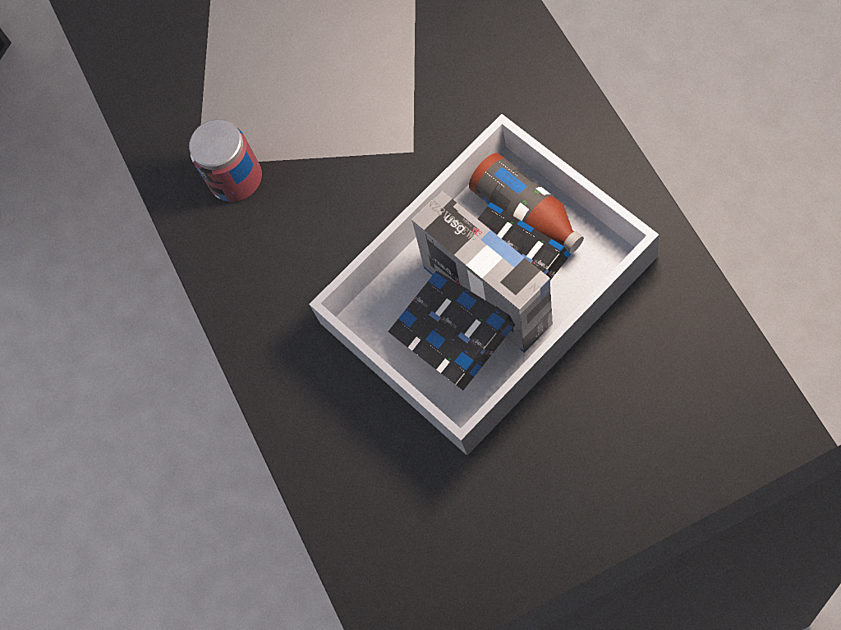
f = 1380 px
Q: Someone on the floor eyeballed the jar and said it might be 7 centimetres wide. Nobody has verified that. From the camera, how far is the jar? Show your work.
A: Actual size ≈ 8.2 cm
Edges: (201, 174), (249, 145)
Apparent size = sqrt((249 - 201)^2 + (174 - 145)^2) = 56 px
Distance from the camera = focal length * actual size / apparent size = 1380 * 8.2 / 56 = 202.1 cm
